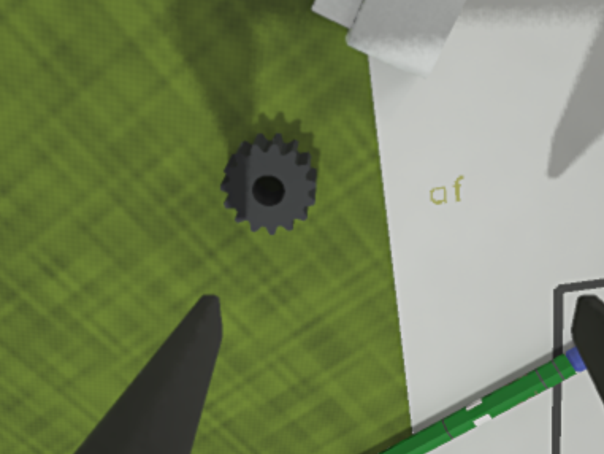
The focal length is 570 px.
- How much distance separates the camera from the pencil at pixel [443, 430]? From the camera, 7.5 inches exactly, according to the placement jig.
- 7.5 inches
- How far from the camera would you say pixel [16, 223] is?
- about 6.9 inches
